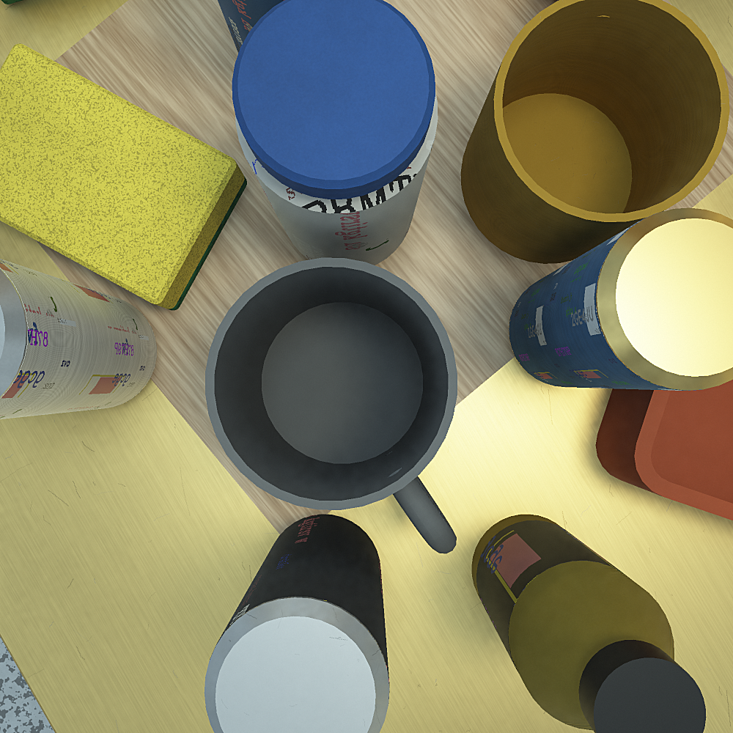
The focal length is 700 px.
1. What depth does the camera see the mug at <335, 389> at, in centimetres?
Roughly 32.7 cm
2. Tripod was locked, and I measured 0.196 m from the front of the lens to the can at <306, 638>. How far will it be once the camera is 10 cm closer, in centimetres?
9.6 cm
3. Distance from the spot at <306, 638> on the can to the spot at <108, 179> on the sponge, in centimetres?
Roughly 21.3 cm
